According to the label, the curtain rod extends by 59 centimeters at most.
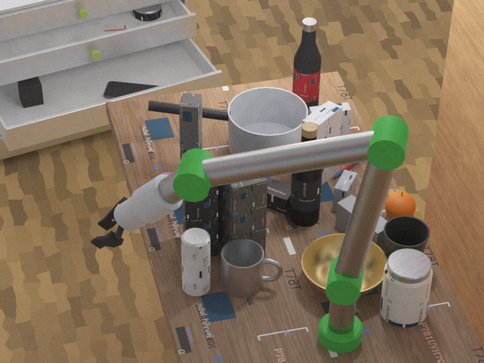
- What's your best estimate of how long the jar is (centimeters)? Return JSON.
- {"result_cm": 15}
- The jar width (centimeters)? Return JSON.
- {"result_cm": 9}
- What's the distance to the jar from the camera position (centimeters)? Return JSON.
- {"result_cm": 237}
